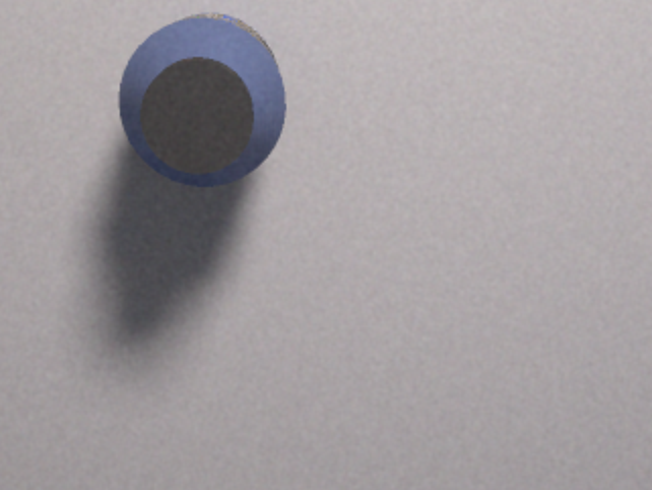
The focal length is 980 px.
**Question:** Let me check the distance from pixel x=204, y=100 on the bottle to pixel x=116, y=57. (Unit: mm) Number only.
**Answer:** 110

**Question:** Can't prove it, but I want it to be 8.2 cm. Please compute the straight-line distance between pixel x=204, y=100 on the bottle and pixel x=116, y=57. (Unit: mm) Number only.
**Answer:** 110

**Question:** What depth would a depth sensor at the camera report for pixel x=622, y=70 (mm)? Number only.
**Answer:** 373

